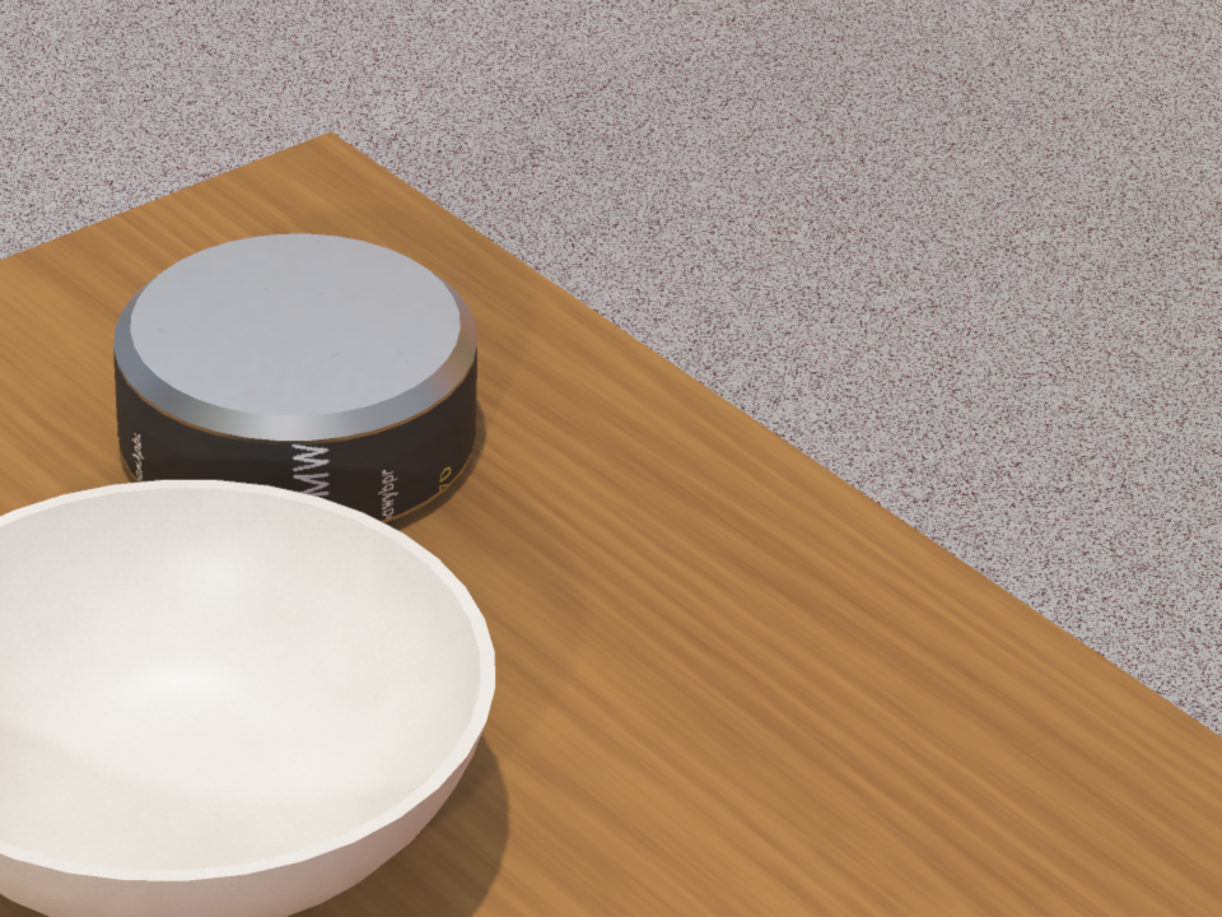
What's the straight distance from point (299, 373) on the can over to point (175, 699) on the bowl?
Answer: 9 cm
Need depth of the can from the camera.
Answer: 90.8 cm
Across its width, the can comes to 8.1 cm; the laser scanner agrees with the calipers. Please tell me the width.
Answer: 8.1 cm
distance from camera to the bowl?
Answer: 82 cm
